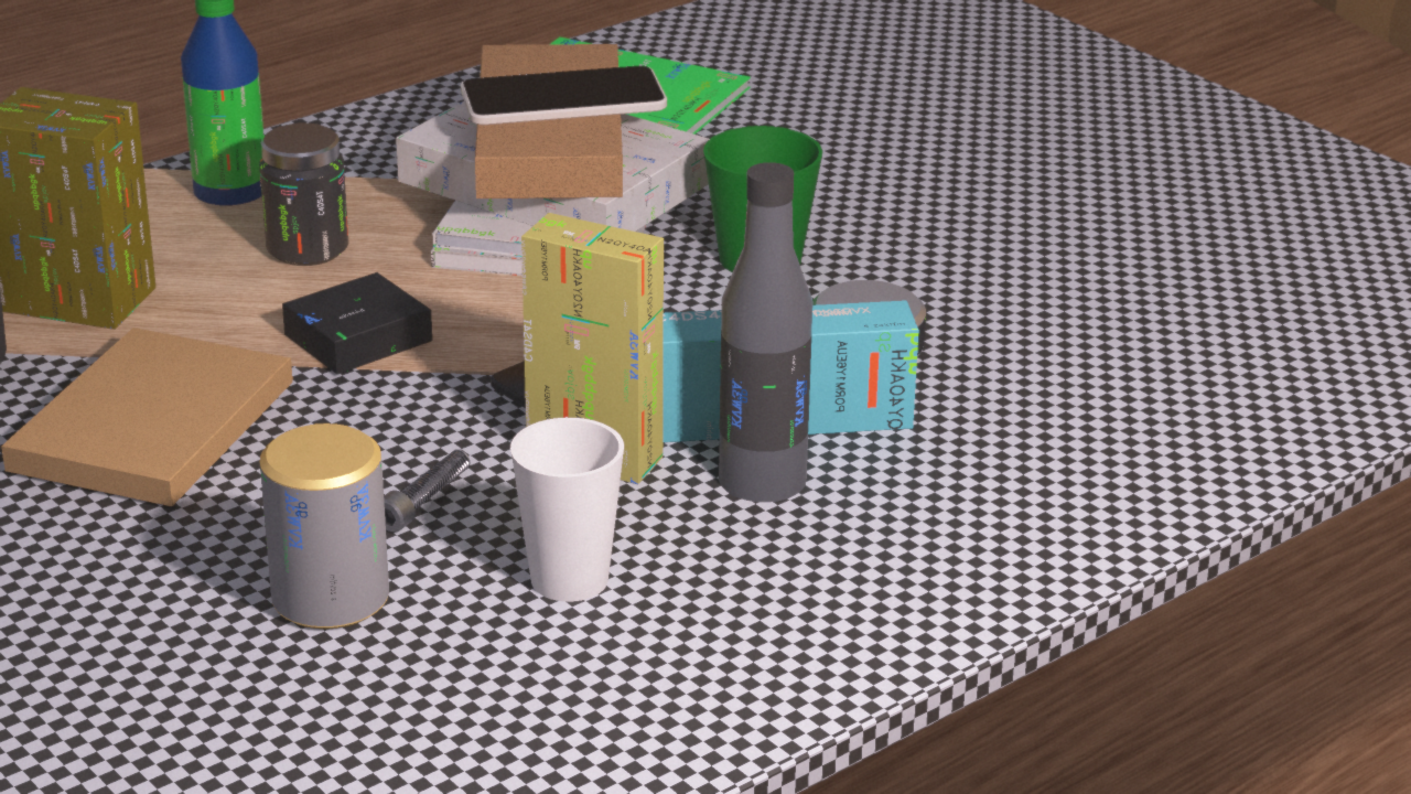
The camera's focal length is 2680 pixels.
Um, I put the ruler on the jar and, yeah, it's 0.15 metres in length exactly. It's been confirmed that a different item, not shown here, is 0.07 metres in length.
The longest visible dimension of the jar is 0.15 metres.
